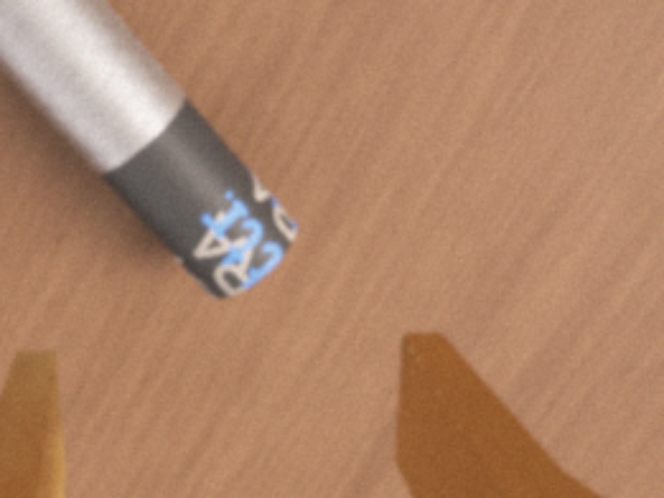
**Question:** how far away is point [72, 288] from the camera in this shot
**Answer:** Roughly 20cm

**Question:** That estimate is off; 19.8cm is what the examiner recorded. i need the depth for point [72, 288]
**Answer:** 19.8cm

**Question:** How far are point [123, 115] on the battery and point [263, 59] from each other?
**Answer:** Roughly 3.3cm

